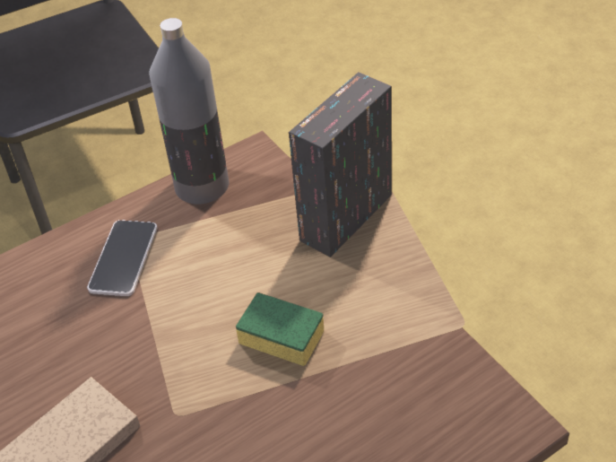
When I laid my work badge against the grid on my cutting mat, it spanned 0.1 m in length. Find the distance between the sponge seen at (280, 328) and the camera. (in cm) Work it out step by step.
Physical span ≈ 10.8 cm
Edge pixels: (242, 315), (317, 341)
Span in the image = √((317 - 242)² + (341 - 315)²) = 79 px
Focal length ≈ 960 px
Depth = focal length × physical span / span in the image = 960 × 10.8 / 79 = 131.2 cm
